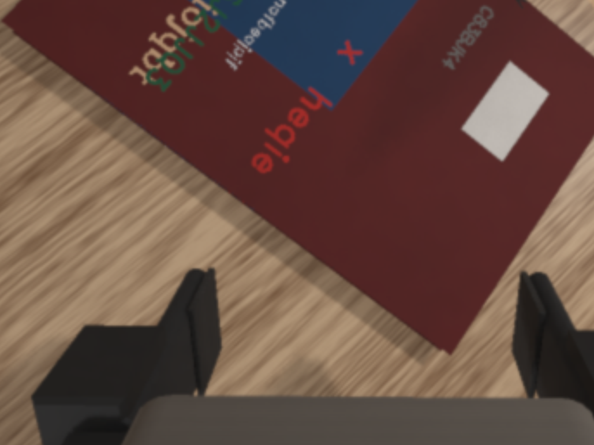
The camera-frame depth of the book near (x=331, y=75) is 20.8 centimeters.
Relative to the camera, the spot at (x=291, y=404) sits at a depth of 9.4 centimeters.
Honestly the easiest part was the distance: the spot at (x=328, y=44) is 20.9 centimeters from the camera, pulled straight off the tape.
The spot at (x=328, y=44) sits 20.9 centimeters from the camera.
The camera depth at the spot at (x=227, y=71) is 20.6 centimeters.
